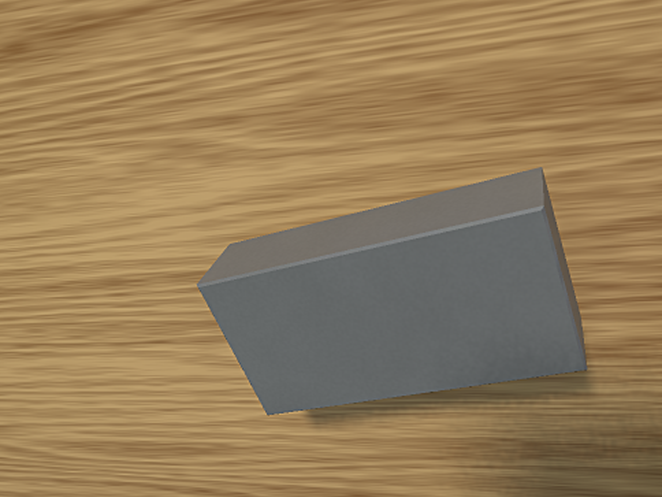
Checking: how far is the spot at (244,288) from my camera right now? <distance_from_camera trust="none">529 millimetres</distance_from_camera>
~126 millimetres
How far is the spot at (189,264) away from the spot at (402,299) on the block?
~55 millimetres
